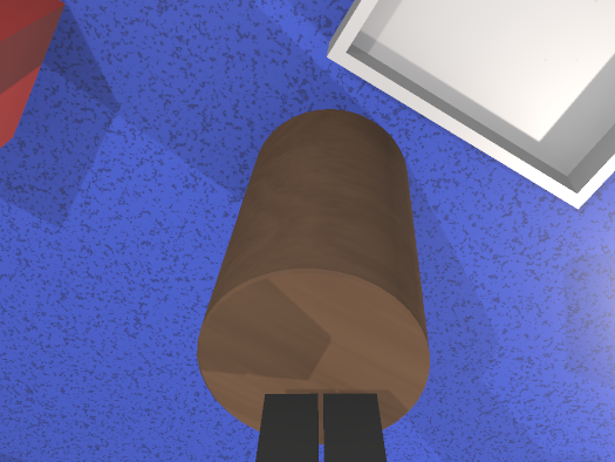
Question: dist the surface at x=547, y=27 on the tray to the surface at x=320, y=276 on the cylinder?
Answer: 0.107 m

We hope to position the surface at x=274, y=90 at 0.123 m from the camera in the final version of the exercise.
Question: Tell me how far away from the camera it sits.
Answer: 0.203 m

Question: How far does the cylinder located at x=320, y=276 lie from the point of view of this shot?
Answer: 0.131 m

